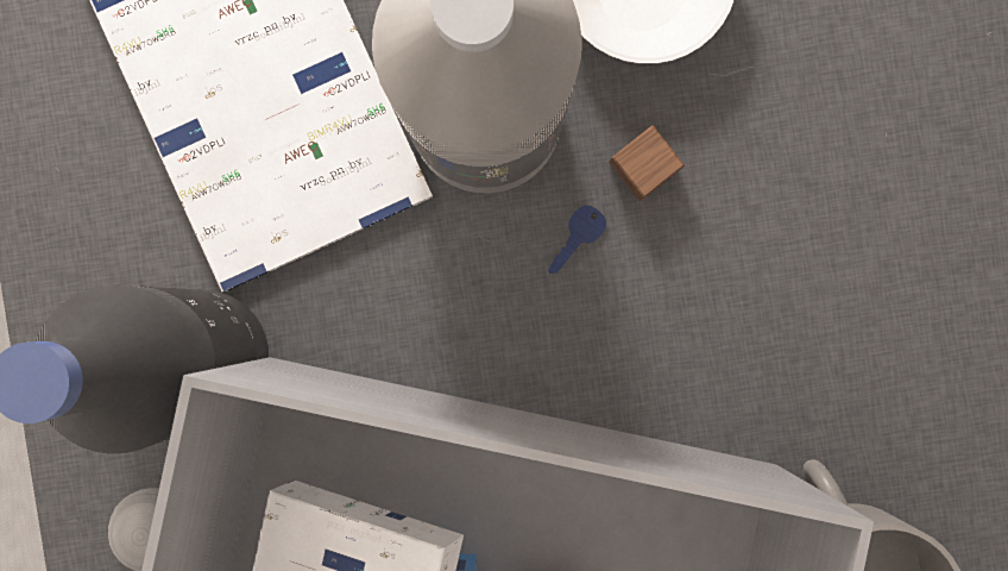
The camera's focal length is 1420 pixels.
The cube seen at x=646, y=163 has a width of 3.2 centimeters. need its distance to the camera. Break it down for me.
Actual size ≈ 3.2 cm (your figure)
Endpoints: (624, 180), (669, 145)
Apparent size = √((669 - 624)² + (180 - 145)²) = 57 px
Distance = focal length · actual size / apparent size = 1420 · 3.2 / 57 = 79.7 cm
